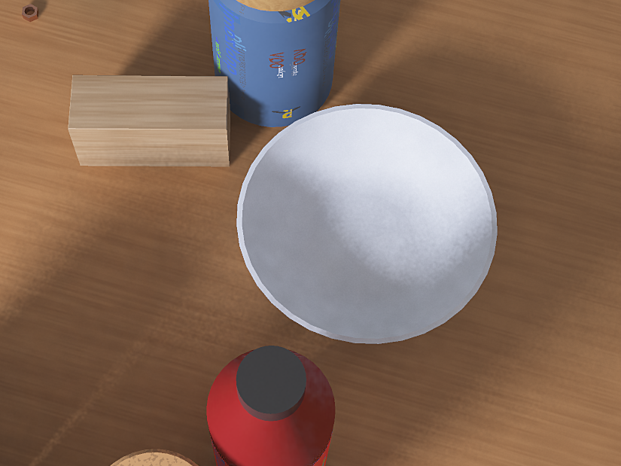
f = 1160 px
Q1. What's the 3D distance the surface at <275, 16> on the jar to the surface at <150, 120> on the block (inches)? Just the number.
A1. 4.3

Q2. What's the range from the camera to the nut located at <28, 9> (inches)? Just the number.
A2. 30

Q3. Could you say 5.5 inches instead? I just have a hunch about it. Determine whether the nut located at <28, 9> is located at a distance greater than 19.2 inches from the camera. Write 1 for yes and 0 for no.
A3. 1

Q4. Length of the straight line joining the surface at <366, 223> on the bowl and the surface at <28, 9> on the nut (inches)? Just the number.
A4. 10.5

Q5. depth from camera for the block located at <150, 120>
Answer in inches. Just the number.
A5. 26.8

